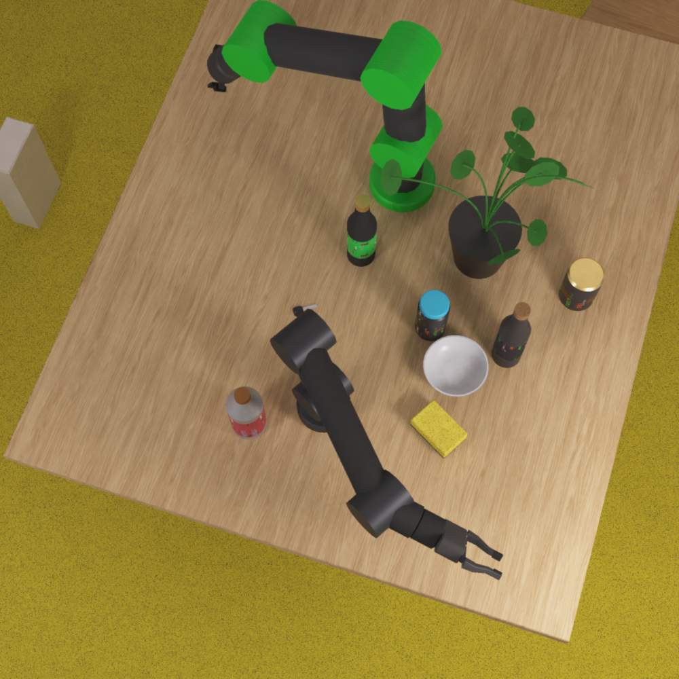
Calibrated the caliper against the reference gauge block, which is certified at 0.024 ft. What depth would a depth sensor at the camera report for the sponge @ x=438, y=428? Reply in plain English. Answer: Along the camera's viewing axis, the sponge @ x=438, y=428 is 7.3 ft out.
